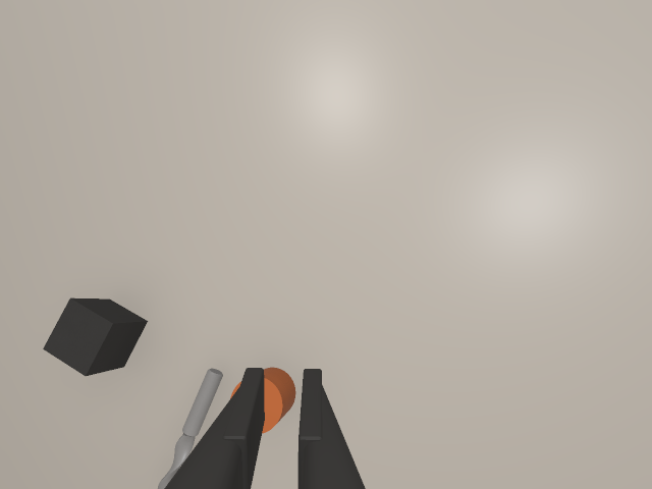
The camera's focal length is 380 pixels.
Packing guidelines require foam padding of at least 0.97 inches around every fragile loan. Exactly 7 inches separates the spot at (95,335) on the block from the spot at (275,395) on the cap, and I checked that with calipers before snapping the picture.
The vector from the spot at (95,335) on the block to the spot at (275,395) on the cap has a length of 7 inches.
